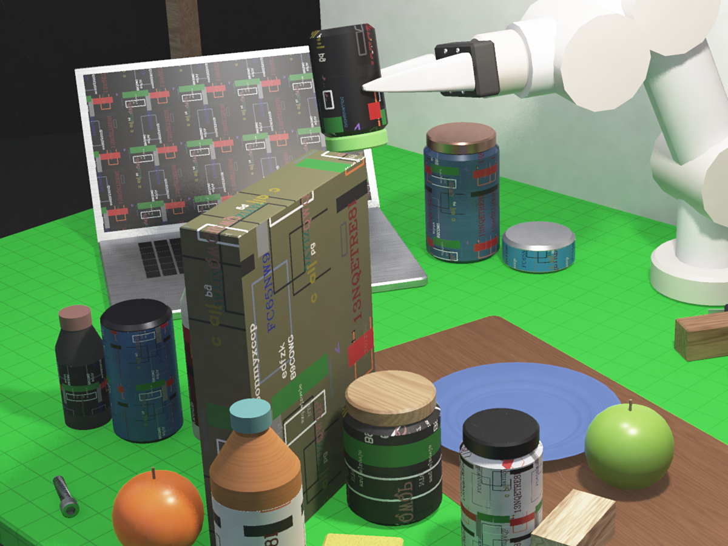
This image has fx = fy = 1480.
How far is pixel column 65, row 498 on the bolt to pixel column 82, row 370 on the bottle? 0.154 meters
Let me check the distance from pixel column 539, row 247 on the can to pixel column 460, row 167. 0.128 meters
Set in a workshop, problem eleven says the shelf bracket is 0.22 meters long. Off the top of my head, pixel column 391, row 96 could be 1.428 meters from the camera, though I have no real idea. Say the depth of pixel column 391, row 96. 2.111 meters
